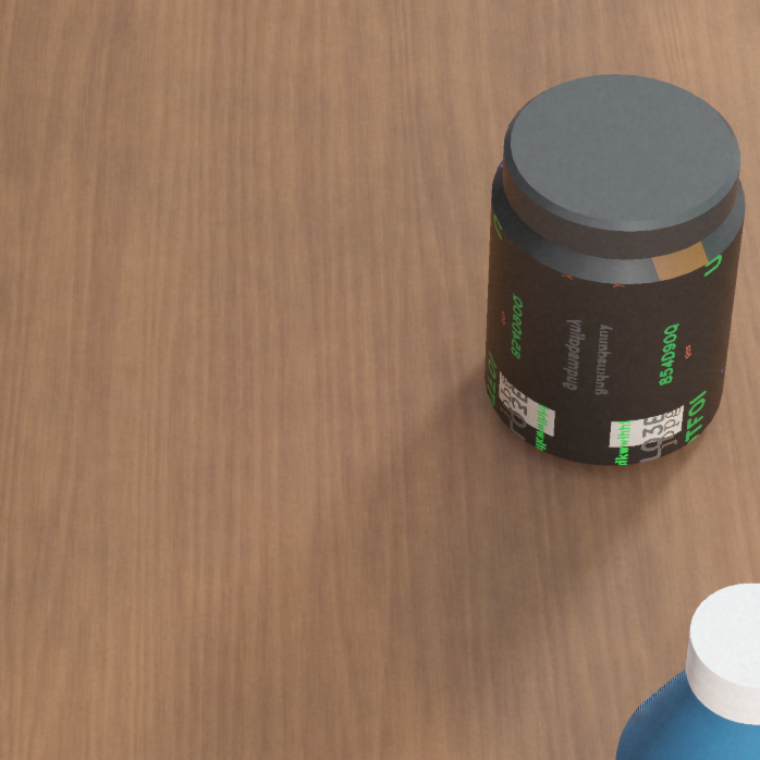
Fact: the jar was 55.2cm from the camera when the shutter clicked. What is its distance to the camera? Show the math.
Depth ≈ 55.2 cm, as given
There's nothing to calculate: the depth is 55.2 cm.
